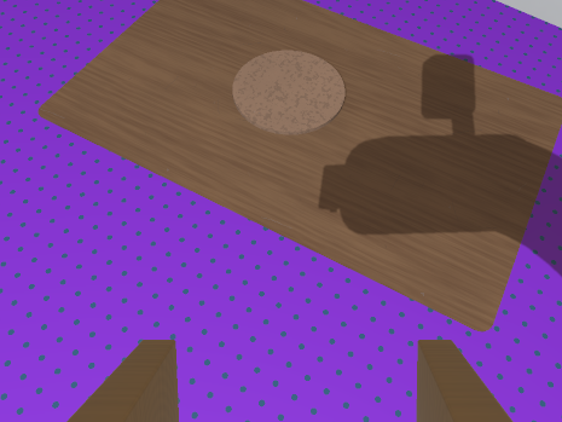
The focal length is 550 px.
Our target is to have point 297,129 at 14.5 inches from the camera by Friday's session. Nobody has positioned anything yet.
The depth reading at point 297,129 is 17.8 inches.
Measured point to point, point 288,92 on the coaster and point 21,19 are 10.6 inches apart.
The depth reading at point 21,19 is 20.7 inches.
